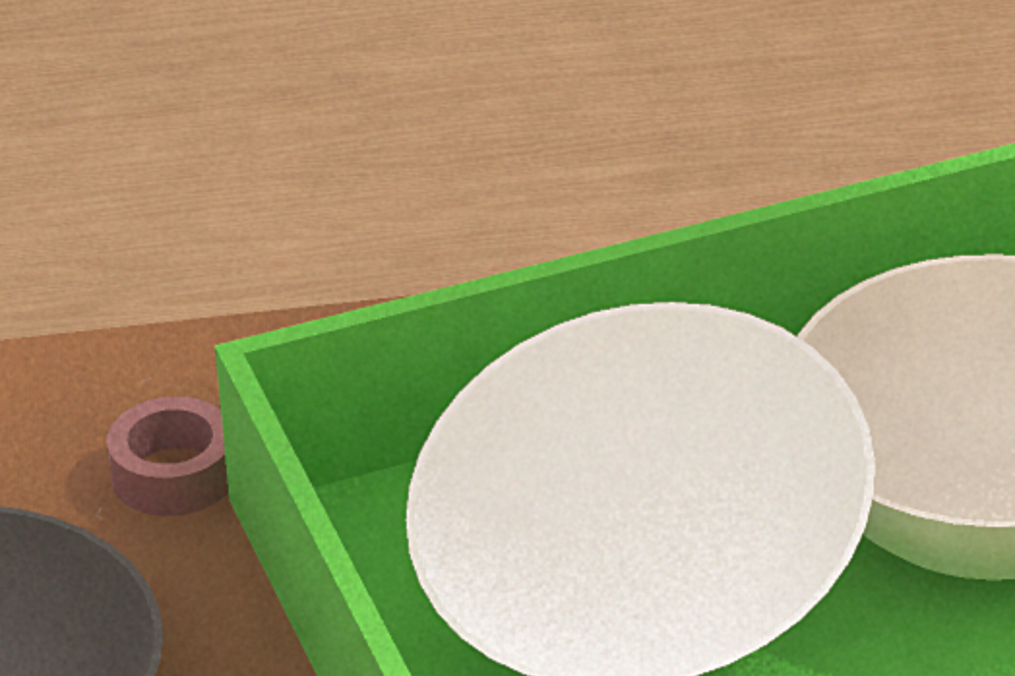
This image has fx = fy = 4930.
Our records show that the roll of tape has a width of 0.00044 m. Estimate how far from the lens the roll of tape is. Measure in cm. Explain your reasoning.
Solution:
0.00044 m can't be right, so I'll go by the picture.
Physical span: about 4.2 cm
Opposite edges: (109, 462), (222, 451)
Apparent span = sqrt((222 - 109)^2 + (462 - 451)^2) = 114 px
Depth = focal length * physical span / apparent span = 4930 * 4.2 / 114 = 181.6 cm
